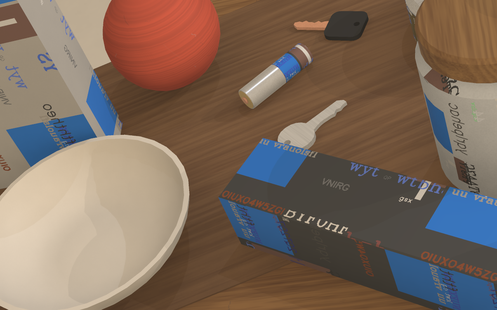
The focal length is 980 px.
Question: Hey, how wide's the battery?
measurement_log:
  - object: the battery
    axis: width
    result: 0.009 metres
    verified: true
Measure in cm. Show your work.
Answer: Physical size ≈ 0.9 cm (given)
So the width is 0.9 cm.
